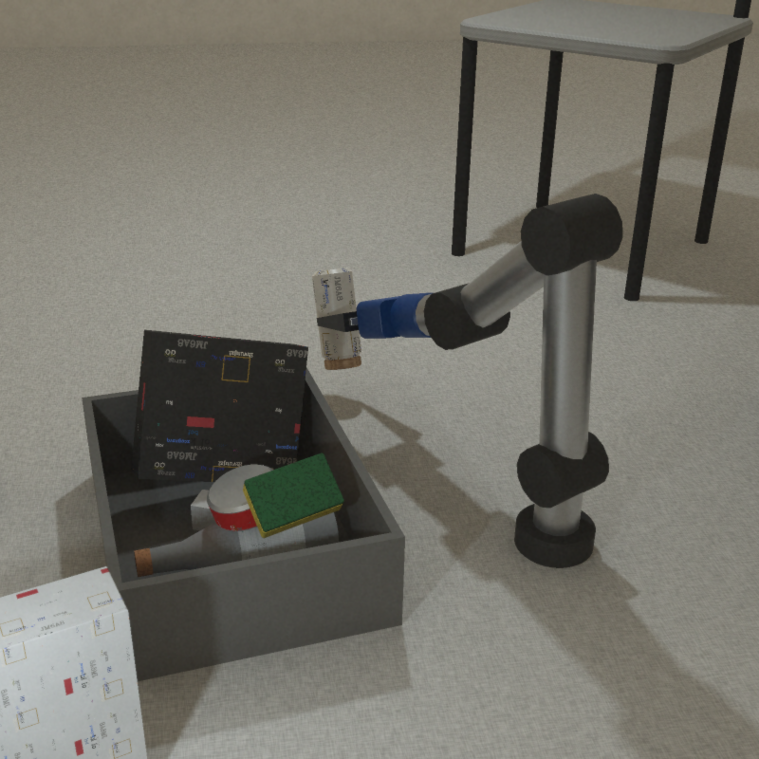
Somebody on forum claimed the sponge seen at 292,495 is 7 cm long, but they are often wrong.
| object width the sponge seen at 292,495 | 7 cm |
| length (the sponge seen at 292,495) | 10 cm |
